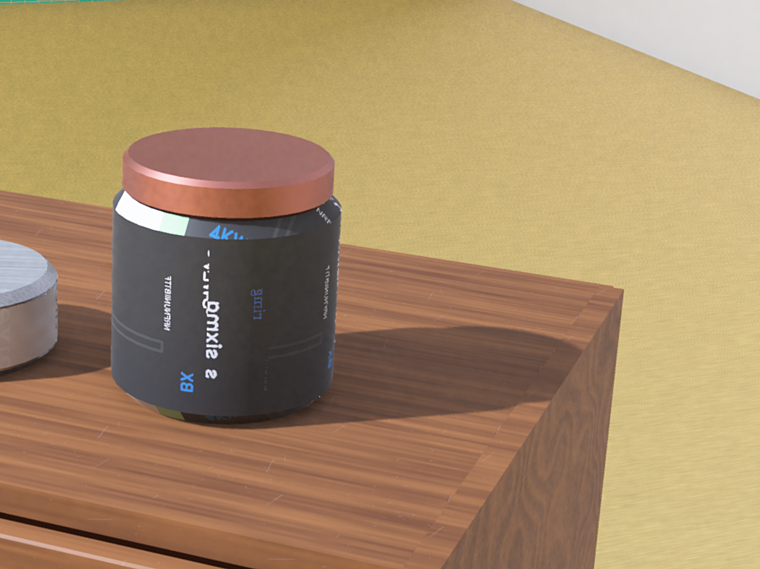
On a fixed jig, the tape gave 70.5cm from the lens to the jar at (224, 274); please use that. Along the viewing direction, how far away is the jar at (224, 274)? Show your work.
Distance = 70.5 cm (your figure)
So the depth is 70.5 cm.
